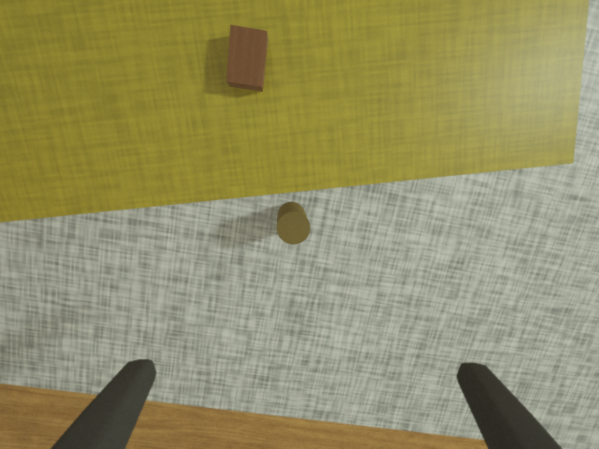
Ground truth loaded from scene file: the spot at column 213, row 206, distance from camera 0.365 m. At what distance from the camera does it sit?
Based on your figure, 0.365 m.

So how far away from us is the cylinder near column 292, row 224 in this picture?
The depth is 0.307 m.

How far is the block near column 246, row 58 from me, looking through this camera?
That's 0.307 m.

